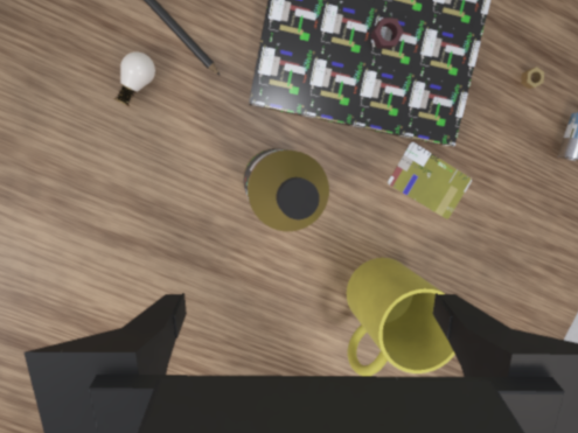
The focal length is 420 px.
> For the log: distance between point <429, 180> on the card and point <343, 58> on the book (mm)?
168
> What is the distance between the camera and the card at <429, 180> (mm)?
479
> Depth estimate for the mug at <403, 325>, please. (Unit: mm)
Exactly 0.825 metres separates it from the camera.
825
